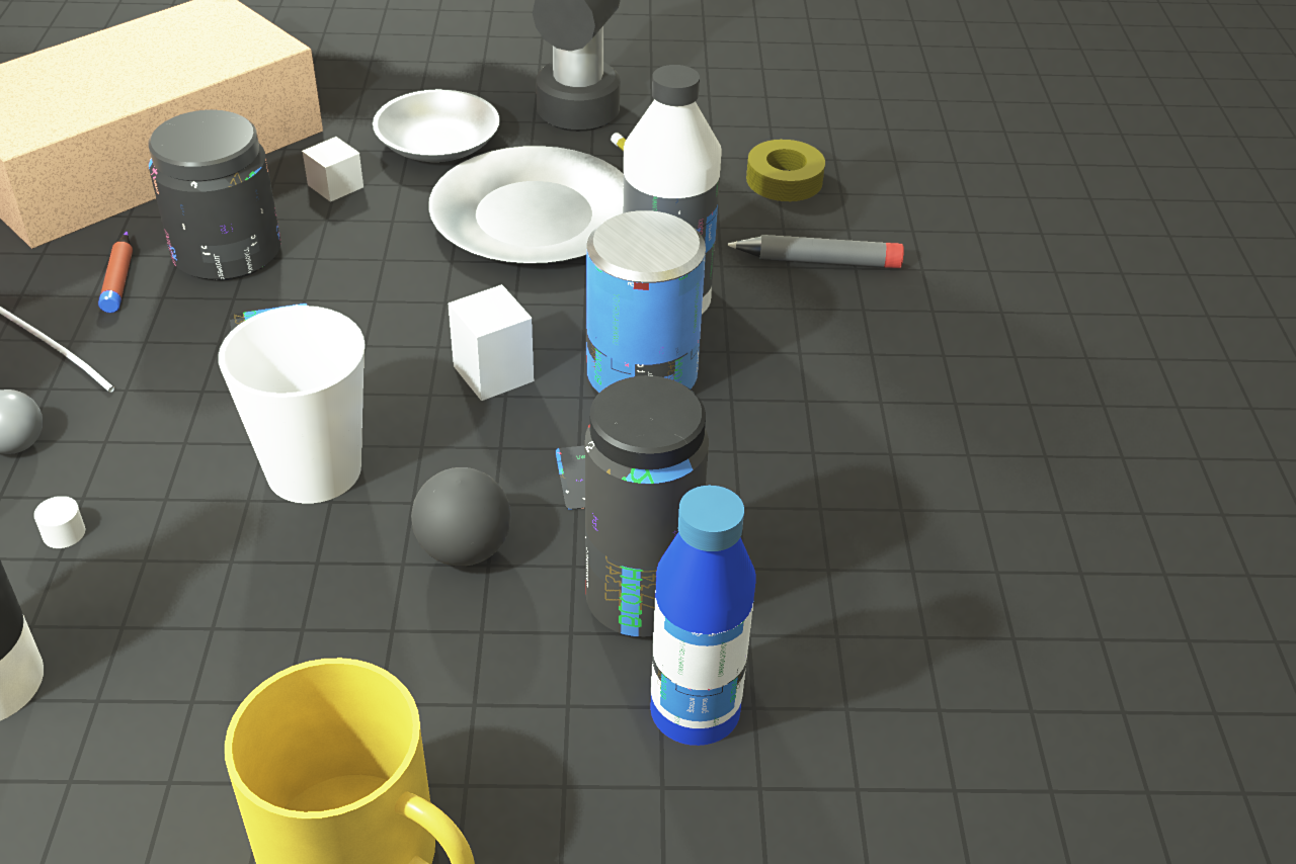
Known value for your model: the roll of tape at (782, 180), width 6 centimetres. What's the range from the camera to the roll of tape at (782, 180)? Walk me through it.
Real size: about 6.0 cm (your figure)
Opposite edges: (747, 170), (823, 170)
Size in pixels = 823 - 747 = 76 px
Focal length: about 1420 px
Distance from the camera = focal length * real size / size in pixels = 1420 * 6.0 / 76 = 112.1 cm
